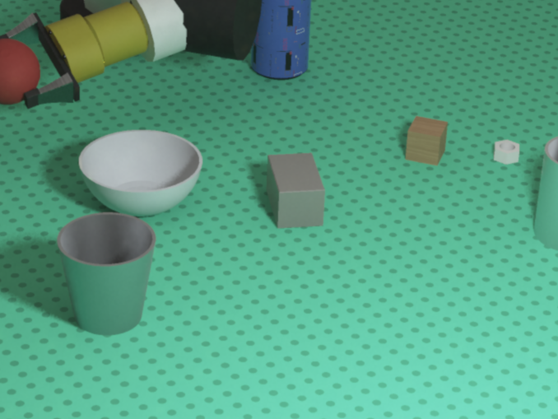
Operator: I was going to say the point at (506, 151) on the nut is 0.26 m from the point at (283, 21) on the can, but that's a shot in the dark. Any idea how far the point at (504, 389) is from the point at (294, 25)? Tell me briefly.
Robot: Just about 0.59 m.
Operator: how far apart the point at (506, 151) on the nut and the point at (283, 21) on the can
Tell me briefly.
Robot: I'd say 0.3 m.
